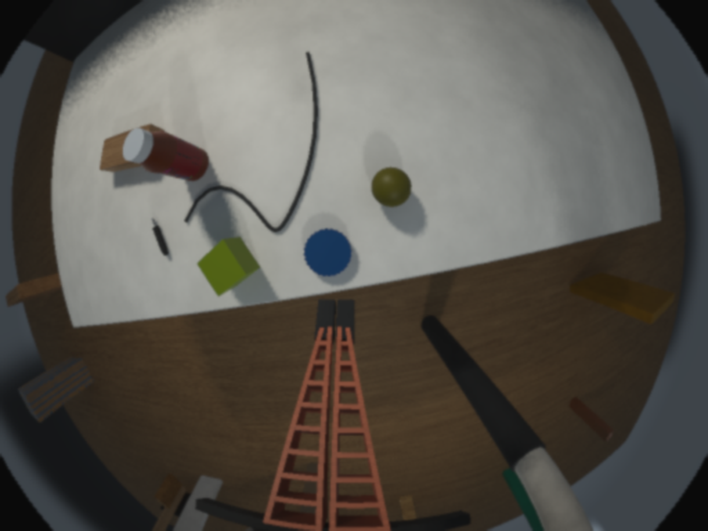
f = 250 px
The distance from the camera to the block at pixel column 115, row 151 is 20 cm.
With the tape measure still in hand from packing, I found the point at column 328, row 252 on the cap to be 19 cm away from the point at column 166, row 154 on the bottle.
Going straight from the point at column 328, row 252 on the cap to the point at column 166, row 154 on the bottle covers 19 cm.
